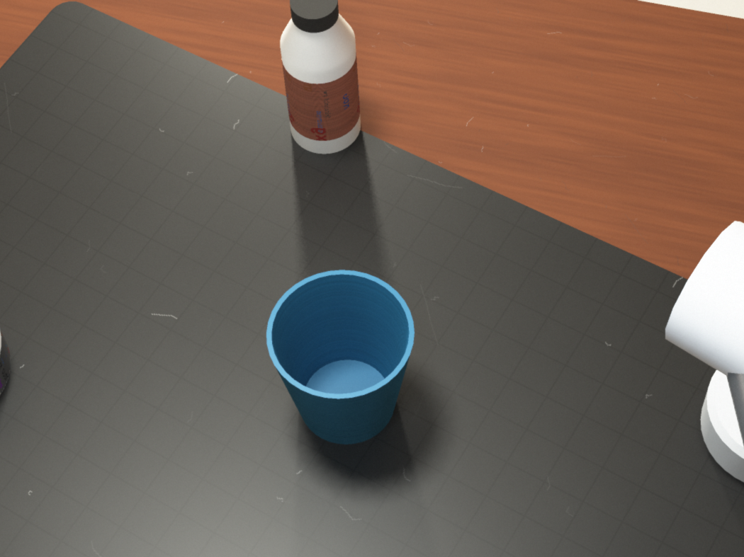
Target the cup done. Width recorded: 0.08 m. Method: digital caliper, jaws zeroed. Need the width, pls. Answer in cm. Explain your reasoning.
Real span = 8.0 cm, as given
So the width is 8.0 cm.
